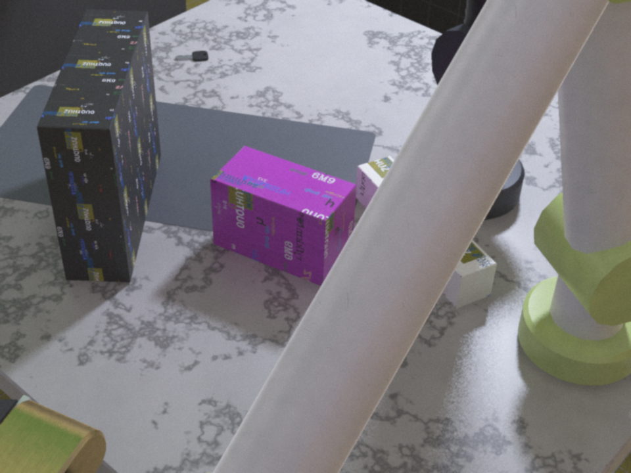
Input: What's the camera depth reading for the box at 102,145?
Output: 31.2 inches
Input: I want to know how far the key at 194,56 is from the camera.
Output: 46.9 inches
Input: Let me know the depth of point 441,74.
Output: 35.8 inches
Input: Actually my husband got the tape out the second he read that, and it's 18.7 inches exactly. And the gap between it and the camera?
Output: 18.7 inches
